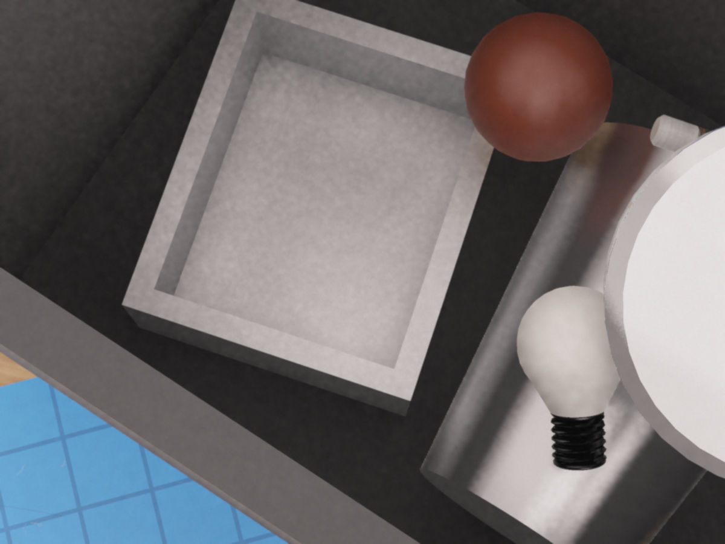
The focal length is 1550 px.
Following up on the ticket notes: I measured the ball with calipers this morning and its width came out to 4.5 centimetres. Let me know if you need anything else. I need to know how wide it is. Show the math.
True size ≈ 4.5 cm (your figure)
There's nothing to calculate: the width is 4.5 cm.
